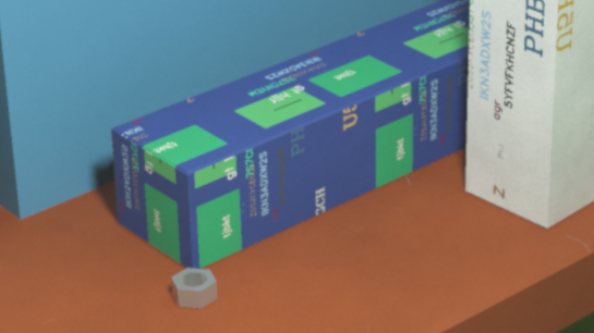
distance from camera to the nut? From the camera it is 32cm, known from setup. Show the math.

Depth = 32.0 cm (your figure)
So the depth is 32.0 cm.
